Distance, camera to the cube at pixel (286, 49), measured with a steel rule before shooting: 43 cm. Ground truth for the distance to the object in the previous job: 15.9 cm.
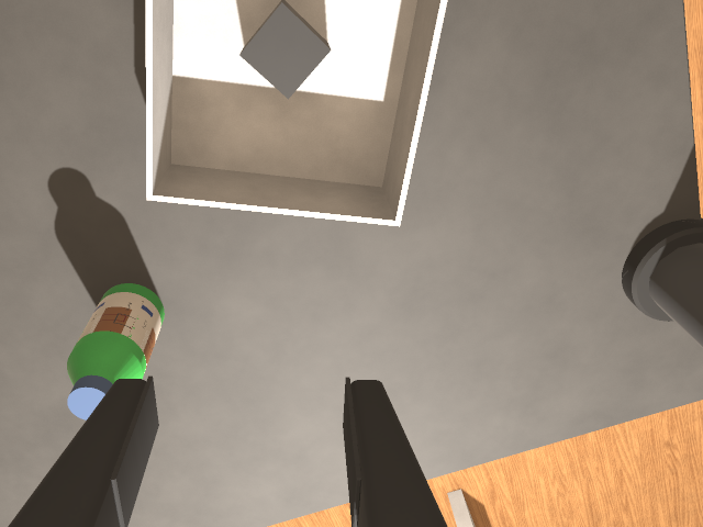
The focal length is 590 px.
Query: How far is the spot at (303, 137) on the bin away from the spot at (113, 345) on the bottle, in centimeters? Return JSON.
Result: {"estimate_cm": 24}
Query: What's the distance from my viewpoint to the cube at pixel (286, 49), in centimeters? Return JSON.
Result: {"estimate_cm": 43}
